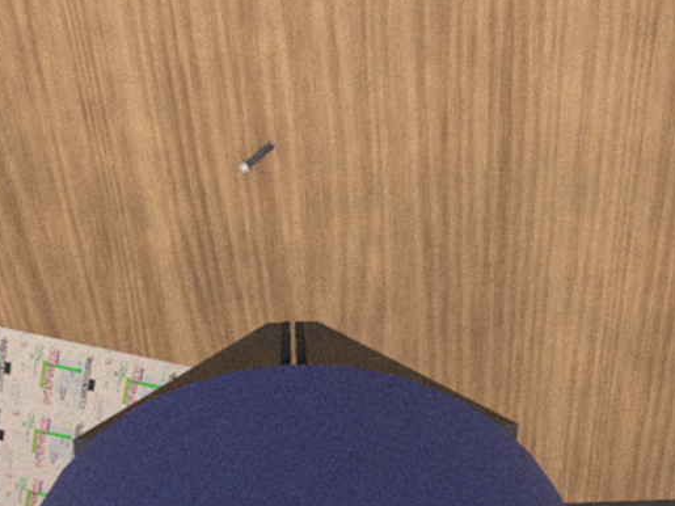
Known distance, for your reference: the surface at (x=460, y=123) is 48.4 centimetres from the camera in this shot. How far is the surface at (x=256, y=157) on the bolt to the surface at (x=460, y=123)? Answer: 16 centimetres
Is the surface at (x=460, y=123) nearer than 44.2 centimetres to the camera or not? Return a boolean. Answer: false
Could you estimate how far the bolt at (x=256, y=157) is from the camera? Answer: 47 centimetres
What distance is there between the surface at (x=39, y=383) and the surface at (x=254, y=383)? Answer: 53.8 centimetres
